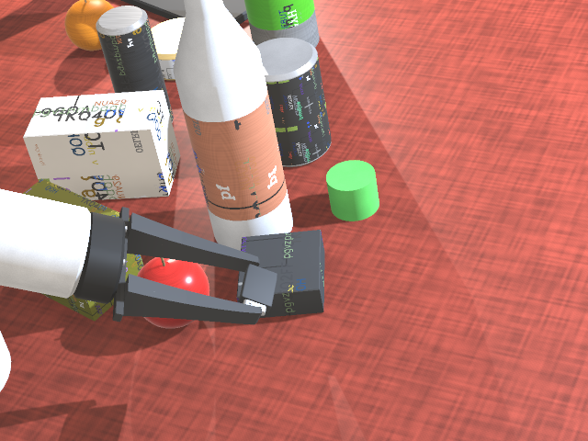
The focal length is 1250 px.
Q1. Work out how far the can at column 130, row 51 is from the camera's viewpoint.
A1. Approx. 125.5 centimeters.

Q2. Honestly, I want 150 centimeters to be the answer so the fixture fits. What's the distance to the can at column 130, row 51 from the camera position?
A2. Approx. 125.5 centimeters.

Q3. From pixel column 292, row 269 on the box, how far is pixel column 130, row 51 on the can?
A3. Approx. 31.5 centimeters.

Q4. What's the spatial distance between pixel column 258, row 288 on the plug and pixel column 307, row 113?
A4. Approx. 29.7 centimeters.

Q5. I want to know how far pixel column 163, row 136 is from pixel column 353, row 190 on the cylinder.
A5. Approx. 21 centimeters.

